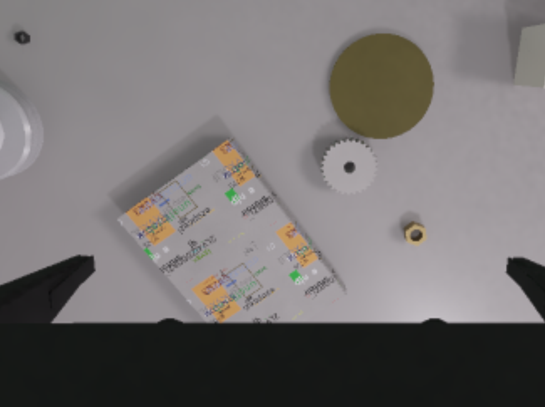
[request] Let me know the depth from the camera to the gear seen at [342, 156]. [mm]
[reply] 362
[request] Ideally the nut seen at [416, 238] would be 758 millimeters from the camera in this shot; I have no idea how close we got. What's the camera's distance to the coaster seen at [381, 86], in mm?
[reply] 349
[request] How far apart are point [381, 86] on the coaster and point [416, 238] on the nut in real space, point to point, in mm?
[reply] 151
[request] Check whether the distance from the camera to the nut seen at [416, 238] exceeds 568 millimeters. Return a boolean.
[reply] false
